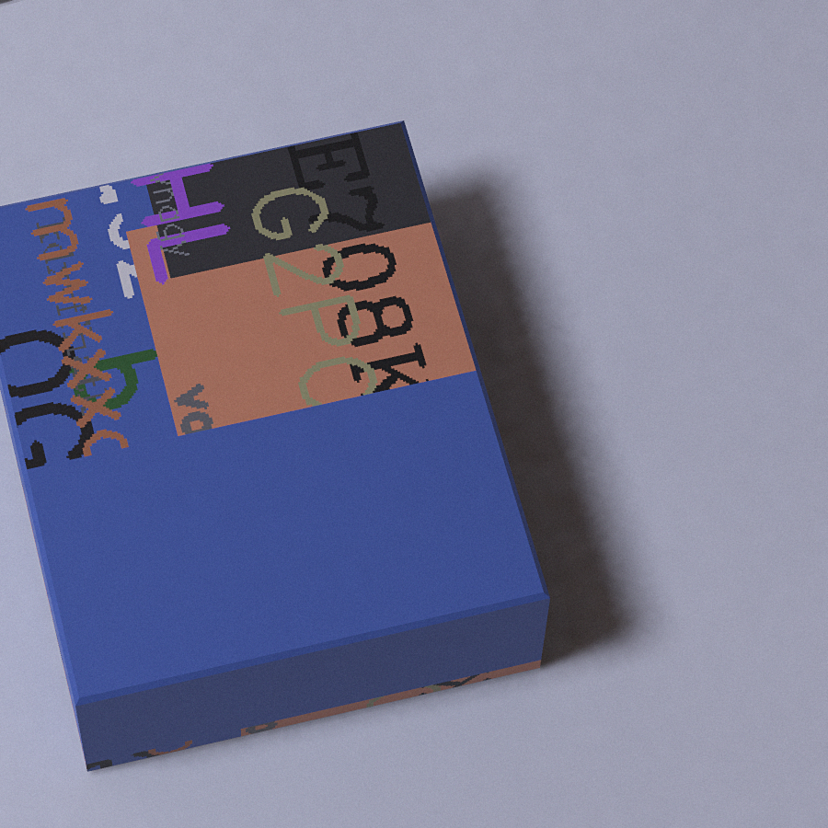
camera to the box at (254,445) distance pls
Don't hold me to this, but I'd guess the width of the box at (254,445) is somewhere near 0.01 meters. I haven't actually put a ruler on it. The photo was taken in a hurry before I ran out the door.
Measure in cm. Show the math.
Actual size ≈ 7.1 cm
Endpoints: (24, 493), (485, 387)
Apparent size = sqrt((485 - 24)^2 + (493 - 387)^2) = 473 px
Focal length ≈ 3260 px
Distance from the camera = focal length * actual size / apparent size = 3260 * 7.1 / 473 = 48.9 cm
